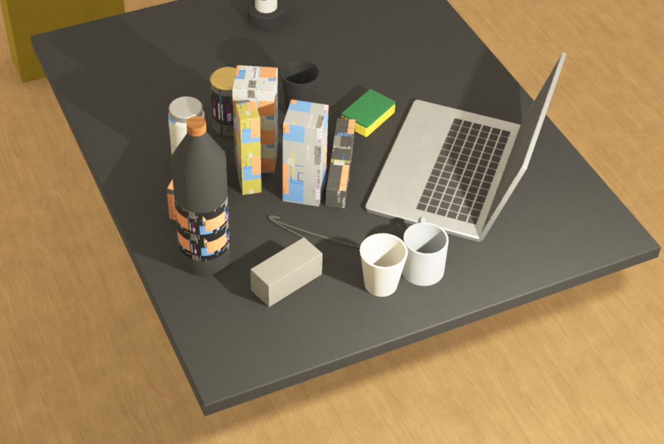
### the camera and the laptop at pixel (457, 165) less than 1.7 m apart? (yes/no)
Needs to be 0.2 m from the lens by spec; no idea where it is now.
no

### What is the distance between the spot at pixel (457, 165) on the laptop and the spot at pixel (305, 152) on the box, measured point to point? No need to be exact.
0.3 m

